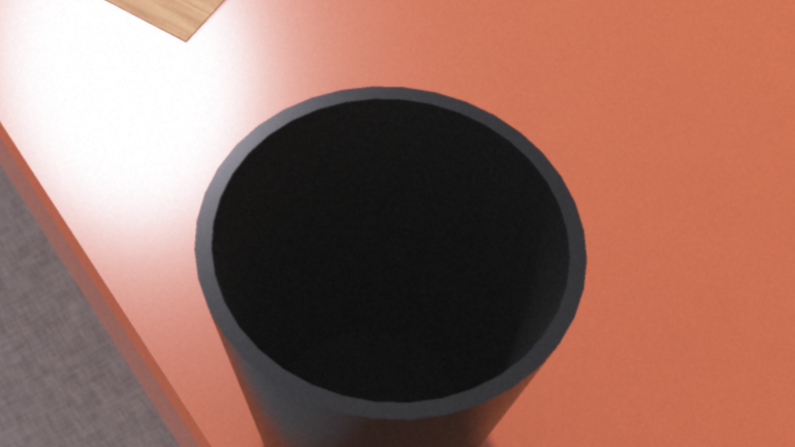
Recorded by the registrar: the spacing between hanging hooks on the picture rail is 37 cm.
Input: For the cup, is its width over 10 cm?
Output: no
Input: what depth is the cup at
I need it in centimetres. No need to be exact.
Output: 28 cm
